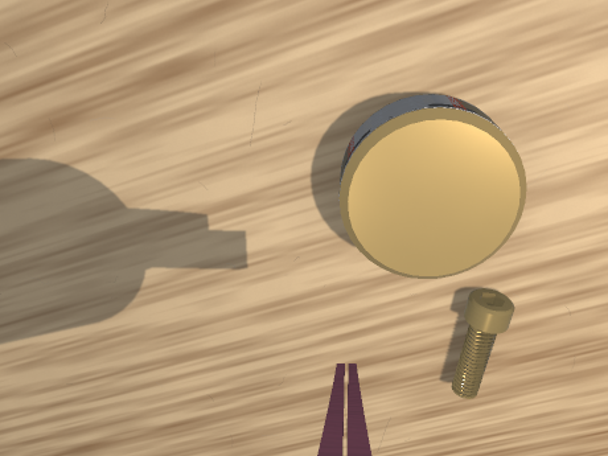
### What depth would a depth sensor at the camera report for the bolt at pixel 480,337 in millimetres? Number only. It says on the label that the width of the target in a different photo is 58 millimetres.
283

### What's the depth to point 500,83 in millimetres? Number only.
240

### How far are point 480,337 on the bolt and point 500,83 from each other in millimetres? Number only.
135

